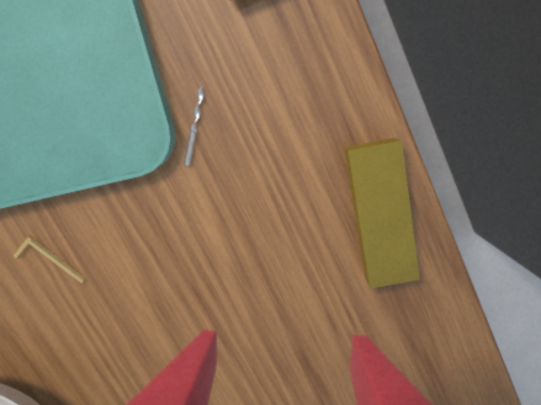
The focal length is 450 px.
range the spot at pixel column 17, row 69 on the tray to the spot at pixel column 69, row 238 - 13.1 cm.
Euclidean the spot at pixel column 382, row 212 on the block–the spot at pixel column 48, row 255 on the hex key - 26.5 cm.
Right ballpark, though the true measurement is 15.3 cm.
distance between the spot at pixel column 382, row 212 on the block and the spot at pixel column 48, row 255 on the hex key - 15.3 cm.
